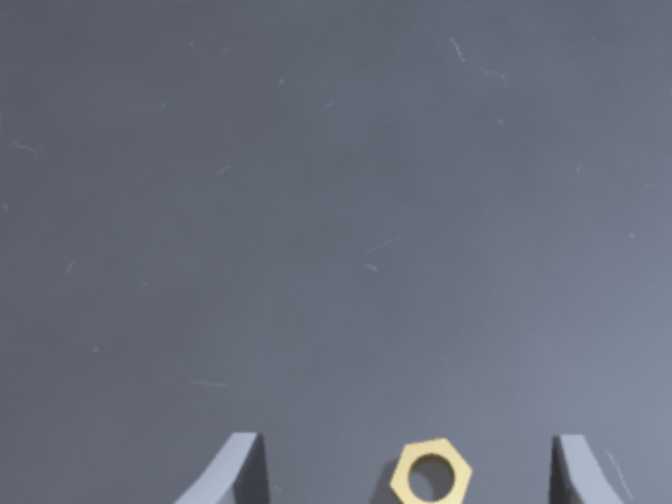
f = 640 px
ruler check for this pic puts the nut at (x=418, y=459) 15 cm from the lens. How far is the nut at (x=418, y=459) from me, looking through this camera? 15 cm.
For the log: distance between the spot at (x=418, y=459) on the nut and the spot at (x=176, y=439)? 6 cm.
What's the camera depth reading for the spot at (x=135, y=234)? 20 cm.
